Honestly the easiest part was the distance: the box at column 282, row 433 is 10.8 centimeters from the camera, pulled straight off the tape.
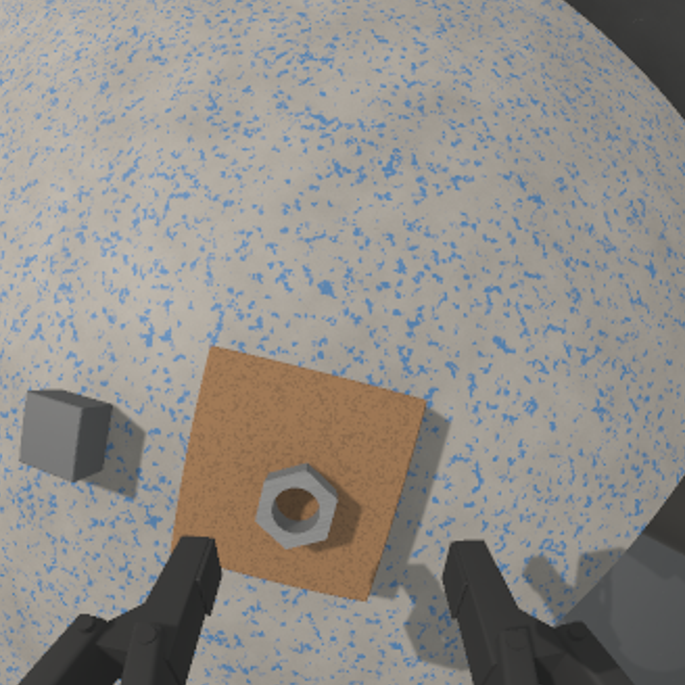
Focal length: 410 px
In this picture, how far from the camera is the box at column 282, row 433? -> 10.8 centimeters
